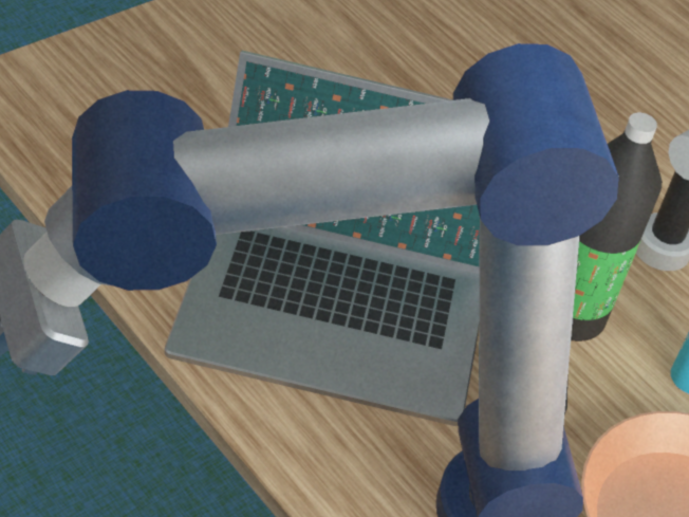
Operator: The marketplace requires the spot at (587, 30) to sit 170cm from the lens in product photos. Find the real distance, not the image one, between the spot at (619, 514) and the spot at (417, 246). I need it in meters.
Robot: 0.4 m
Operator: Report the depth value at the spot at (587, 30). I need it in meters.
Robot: 2.11 m
